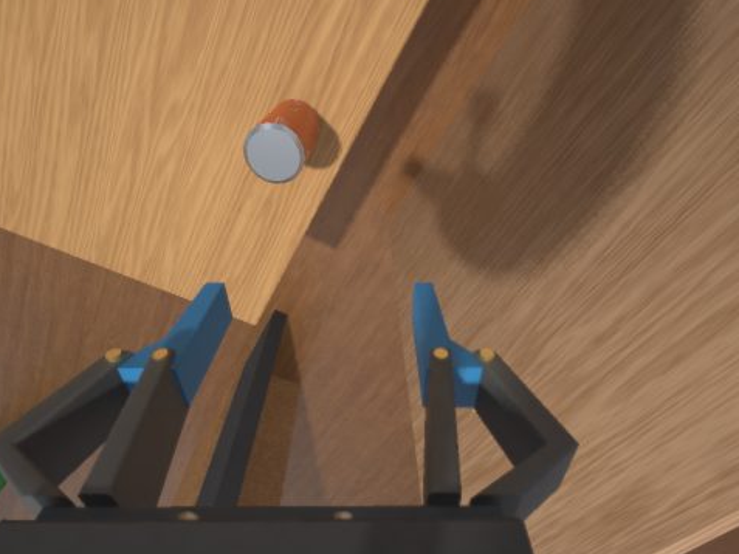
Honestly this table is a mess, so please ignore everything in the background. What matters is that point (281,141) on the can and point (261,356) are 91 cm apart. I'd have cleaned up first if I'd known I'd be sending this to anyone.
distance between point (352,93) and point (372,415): 142 cm.
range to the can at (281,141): 29 cm.
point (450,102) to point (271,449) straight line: 112 cm.
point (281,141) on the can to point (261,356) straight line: 91 cm.
